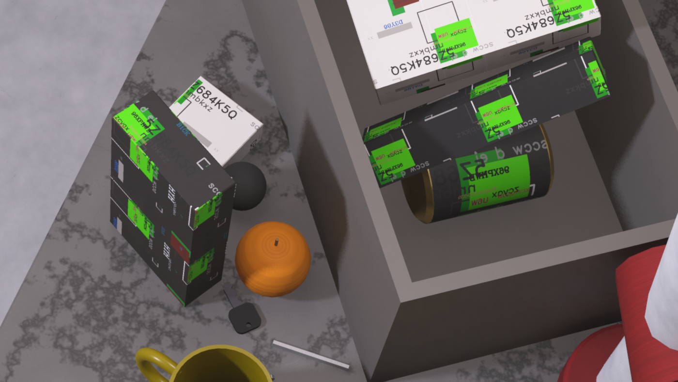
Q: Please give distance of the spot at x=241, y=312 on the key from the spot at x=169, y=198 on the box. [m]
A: 0.17 m
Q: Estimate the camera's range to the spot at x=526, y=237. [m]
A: 1.49 m
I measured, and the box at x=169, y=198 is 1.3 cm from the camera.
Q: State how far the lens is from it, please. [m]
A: It looks closer to 1.3 m, so I'd double-check that 1.3 cm.
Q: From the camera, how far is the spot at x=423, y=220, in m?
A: 1.46 m
